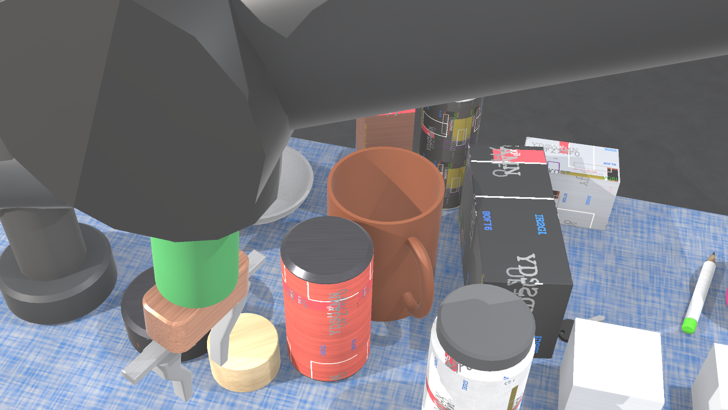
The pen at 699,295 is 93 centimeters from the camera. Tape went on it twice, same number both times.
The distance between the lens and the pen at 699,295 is 93 centimeters.
